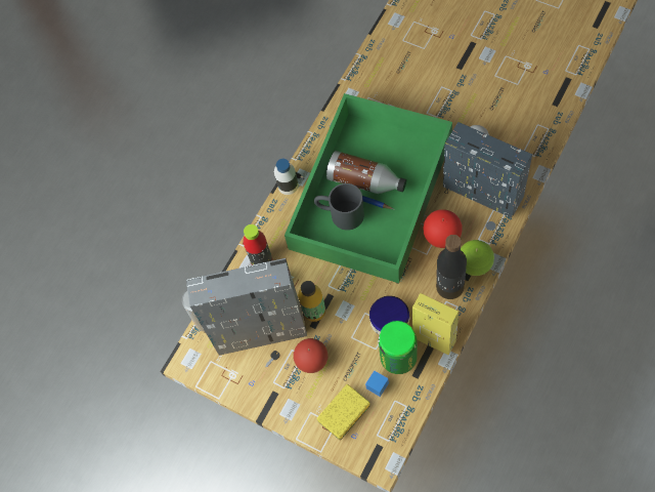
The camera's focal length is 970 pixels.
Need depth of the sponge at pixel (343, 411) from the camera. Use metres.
1.99 m.

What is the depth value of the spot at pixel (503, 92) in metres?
2.3 m.

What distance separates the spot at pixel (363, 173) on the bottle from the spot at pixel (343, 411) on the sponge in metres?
0.53 m.

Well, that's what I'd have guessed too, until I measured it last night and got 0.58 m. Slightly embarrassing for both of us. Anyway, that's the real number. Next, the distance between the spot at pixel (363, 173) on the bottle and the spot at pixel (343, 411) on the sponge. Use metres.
0.58 m.

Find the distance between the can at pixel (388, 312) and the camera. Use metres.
2.25 m.

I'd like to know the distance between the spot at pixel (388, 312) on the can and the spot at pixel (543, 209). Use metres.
1.37 m.

